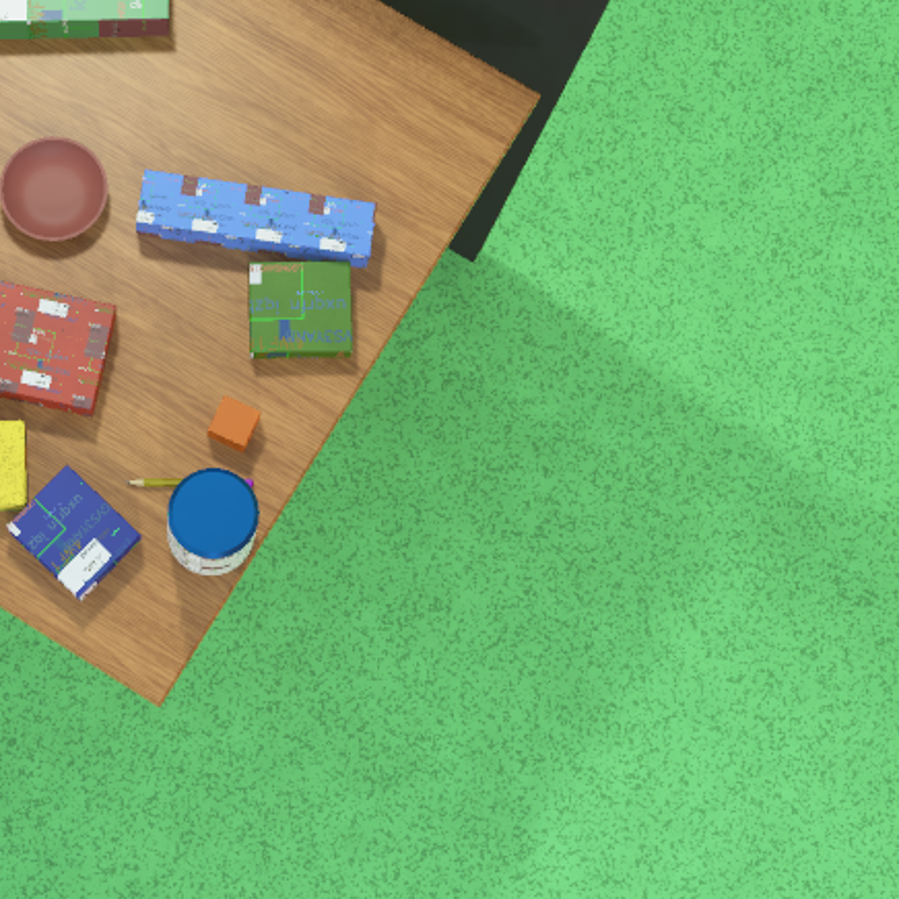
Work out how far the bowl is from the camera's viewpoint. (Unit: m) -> 1.89
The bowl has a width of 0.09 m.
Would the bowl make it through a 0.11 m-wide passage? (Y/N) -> Y.
